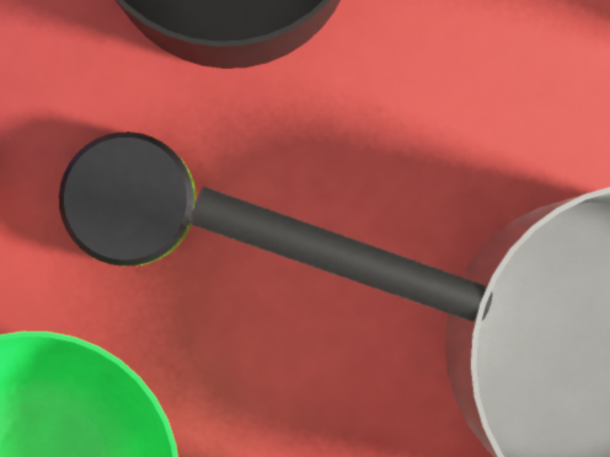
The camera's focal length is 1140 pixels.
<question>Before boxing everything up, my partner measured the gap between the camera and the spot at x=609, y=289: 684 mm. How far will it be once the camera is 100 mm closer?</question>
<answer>584 mm</answer>
